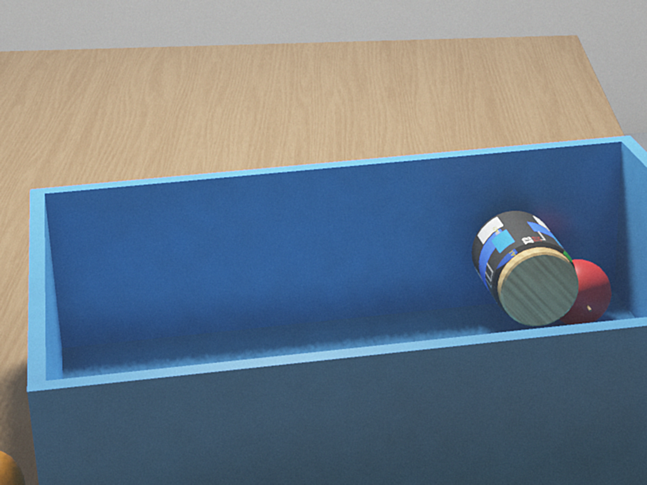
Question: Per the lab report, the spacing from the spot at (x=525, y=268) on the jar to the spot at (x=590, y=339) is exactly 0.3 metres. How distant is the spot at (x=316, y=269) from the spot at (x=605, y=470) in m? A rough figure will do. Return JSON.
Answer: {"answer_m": 0.5}

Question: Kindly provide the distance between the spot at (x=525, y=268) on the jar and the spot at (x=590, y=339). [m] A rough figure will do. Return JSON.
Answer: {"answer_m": 0.3}

